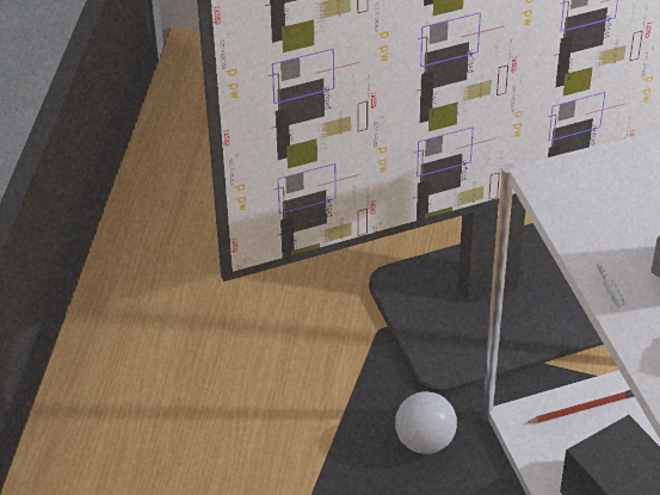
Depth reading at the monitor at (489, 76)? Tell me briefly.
I'd say 1.5m.
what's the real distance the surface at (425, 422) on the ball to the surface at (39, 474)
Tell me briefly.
Roughly 0.36m.
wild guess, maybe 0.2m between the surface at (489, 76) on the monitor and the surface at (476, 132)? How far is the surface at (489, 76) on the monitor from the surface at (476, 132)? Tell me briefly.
Approximately 0.06m.
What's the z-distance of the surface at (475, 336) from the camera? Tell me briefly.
The depth is 1.7m.
